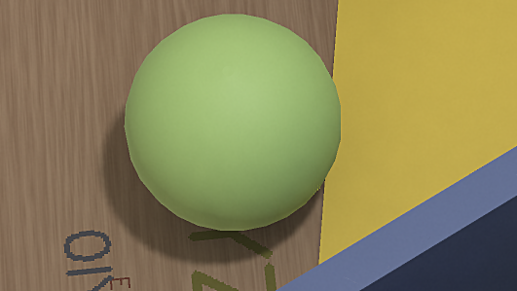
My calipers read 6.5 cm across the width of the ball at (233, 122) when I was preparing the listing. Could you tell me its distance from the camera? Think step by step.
Actual size ≈ 6.5 cm (your figure)
Opposite edges: (125, 122), (340, 122)
Size in pixels = 340 − 125 = 215 px
Focal length ≈ 2400 px
Distance from the camera = focal length × actual size / size in pixels = 2400 × 6.5 / 215 = 72.6 cm
